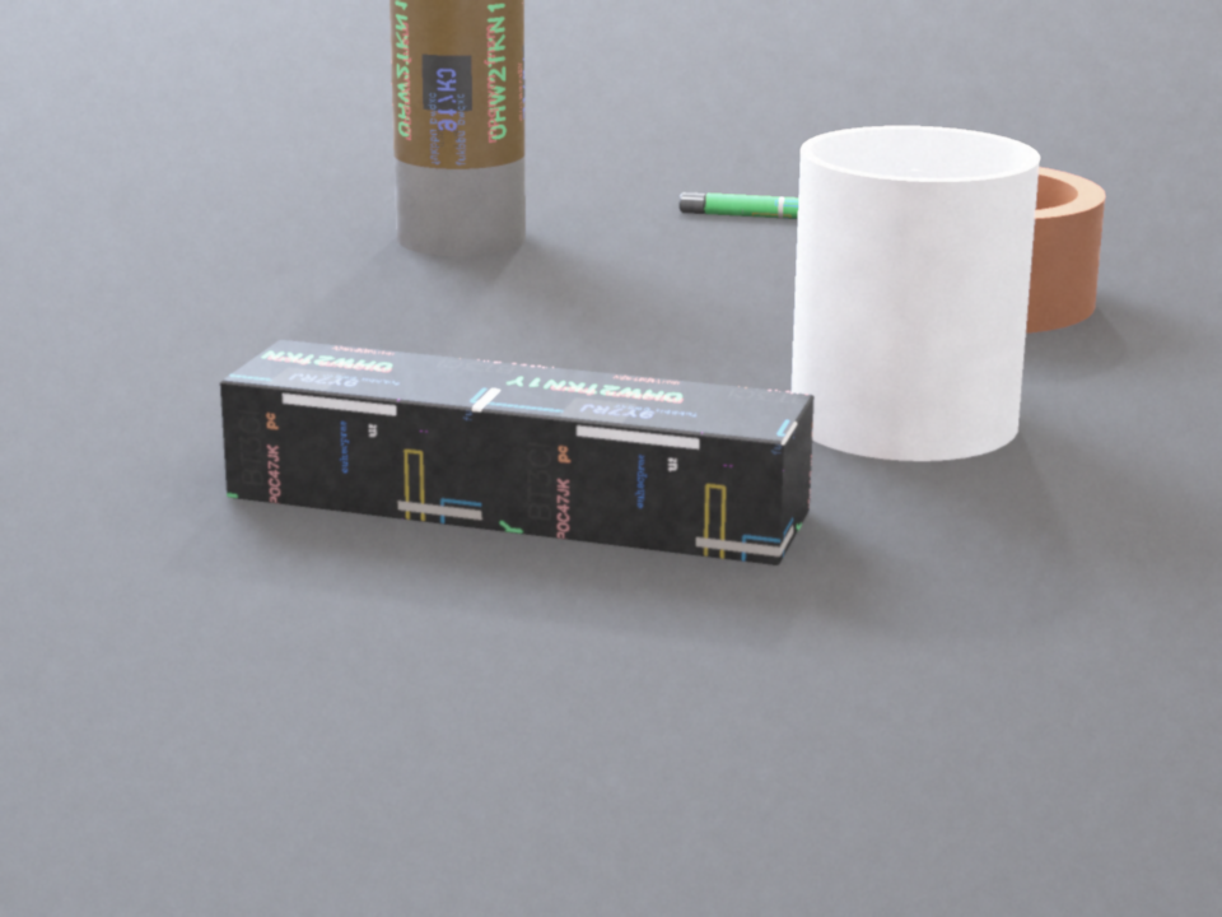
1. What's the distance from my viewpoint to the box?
677 mm
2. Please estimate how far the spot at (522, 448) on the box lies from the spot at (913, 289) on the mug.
148 mm
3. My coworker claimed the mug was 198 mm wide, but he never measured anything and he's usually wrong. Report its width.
79 mm
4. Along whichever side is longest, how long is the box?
190 mm
